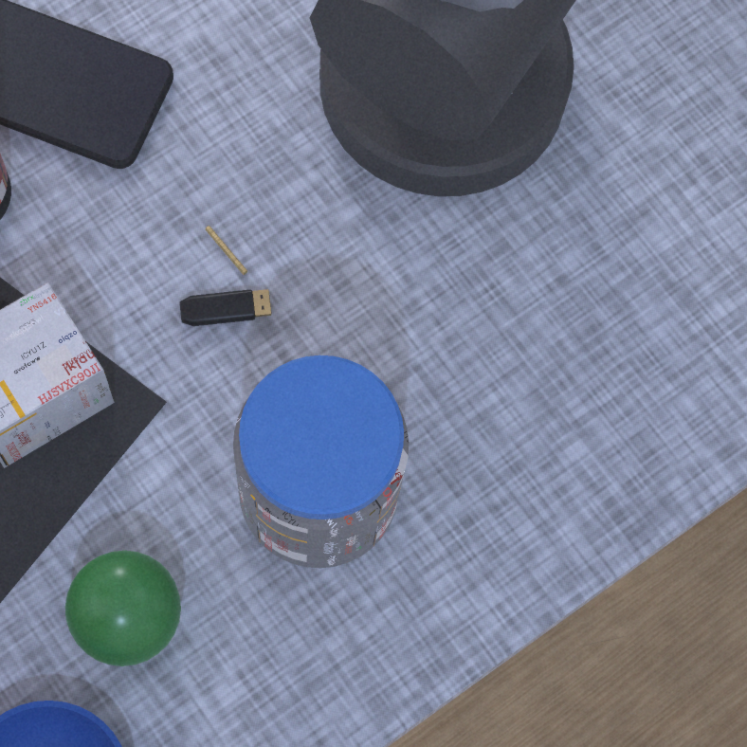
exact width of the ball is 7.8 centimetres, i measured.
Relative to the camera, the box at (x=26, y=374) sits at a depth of 124.9 centimetres.
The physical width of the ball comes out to 7.8 centimetres.
